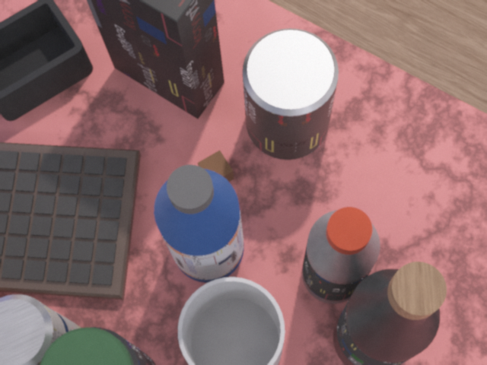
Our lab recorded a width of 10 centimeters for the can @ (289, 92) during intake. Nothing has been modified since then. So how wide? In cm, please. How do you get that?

Actual size ~ 10.0 cm (given)
There's nothing to calculate: the width is 10.0 cm.
